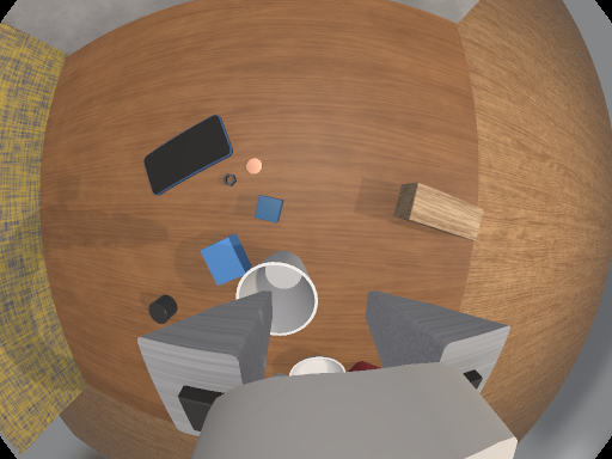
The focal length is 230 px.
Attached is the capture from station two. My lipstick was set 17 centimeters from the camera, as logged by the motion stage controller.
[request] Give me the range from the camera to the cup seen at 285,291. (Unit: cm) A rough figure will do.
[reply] The depth is 31 centimeters.
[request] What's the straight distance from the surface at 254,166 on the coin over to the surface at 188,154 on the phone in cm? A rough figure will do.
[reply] approx 10 centimeters
